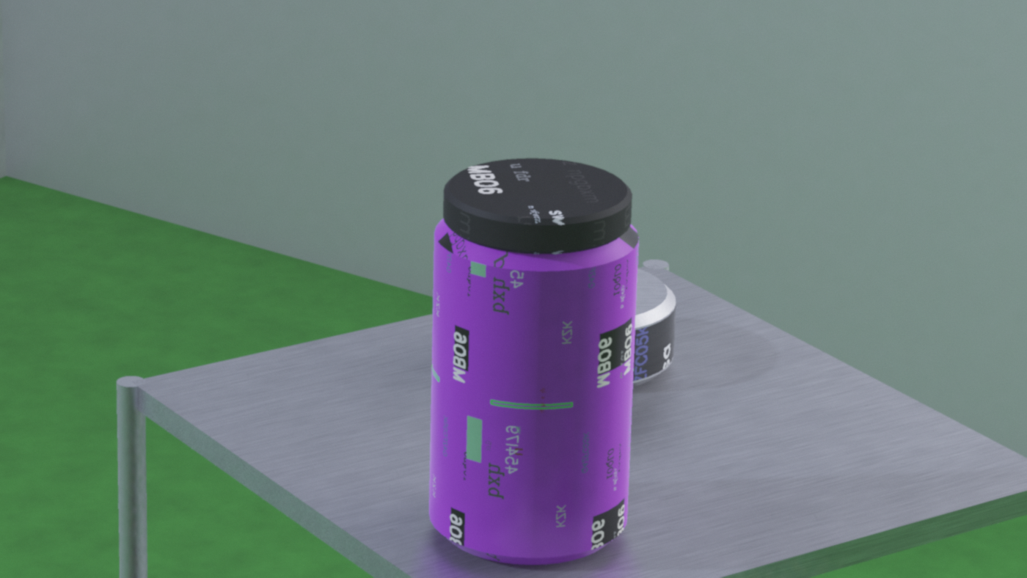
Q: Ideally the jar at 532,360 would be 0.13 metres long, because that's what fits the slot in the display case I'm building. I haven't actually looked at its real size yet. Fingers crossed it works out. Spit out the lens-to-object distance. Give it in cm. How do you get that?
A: Actual span ~ 16.4 cm
Edge pixels: (528, 564), (538, 159)
Span in the image = sqrt((538 - 528)**2 + (564 - 159)**2) = 405 px
Focal length ~ 3590 px
Distance from the camera = focal length * actual span / span in the image = 3590 * 16.4 / 405 = 145.4 cm
